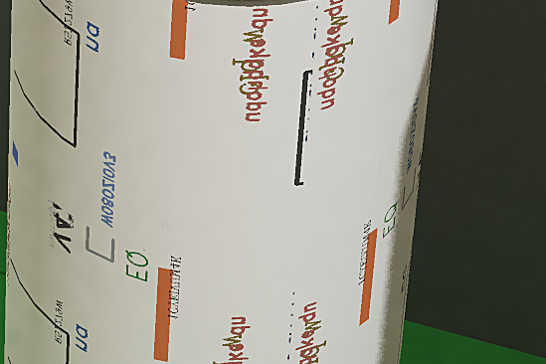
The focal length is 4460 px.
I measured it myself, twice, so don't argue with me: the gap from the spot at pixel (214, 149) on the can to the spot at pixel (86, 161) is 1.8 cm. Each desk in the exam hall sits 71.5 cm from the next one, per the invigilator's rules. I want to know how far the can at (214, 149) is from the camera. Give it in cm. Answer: 53.1
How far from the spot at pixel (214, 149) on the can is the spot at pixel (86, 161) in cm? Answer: 1.8
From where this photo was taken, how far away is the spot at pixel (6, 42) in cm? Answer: 64.9
